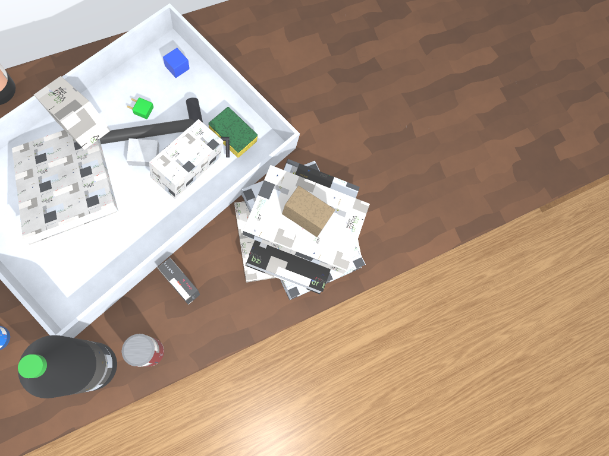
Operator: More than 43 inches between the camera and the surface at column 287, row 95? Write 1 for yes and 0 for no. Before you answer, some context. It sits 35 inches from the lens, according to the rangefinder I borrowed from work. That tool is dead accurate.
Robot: 0.
